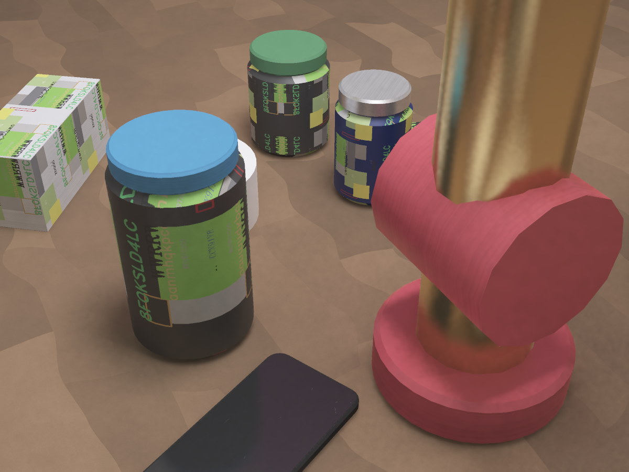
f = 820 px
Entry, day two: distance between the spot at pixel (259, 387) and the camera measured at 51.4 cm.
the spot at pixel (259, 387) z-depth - 51.4 cm
